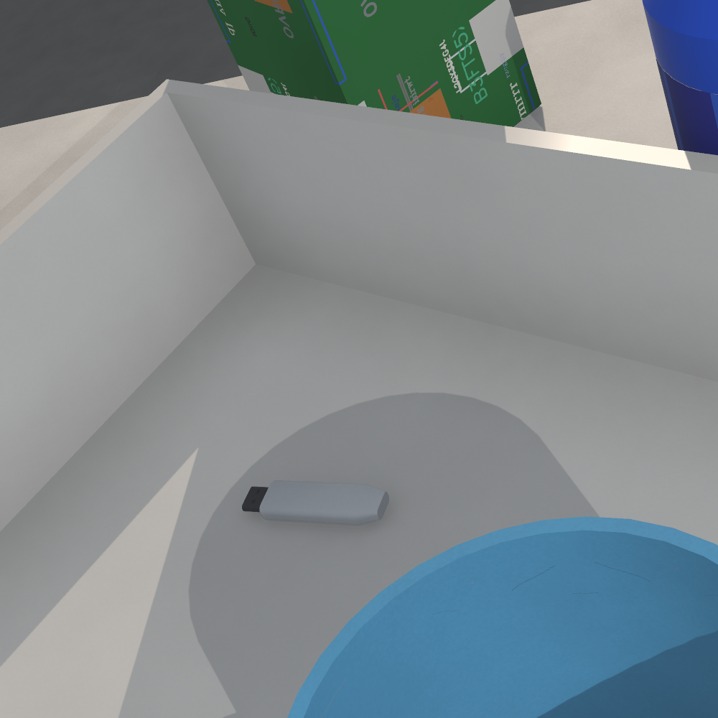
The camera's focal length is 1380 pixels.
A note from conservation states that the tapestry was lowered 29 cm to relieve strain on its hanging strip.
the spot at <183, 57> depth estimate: 237 cm
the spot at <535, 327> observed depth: 40 cm
